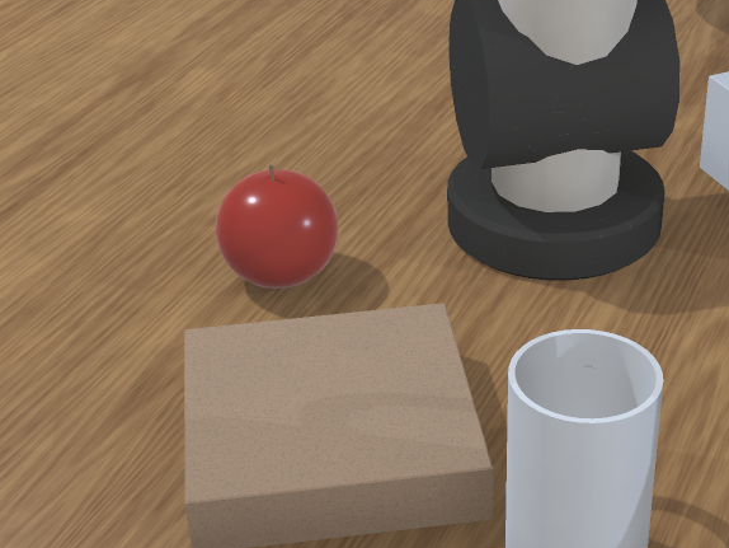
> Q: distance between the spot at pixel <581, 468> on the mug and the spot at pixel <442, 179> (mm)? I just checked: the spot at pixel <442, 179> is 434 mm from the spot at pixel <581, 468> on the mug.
434 mm
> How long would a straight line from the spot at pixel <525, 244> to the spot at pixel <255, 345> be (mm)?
197 mm
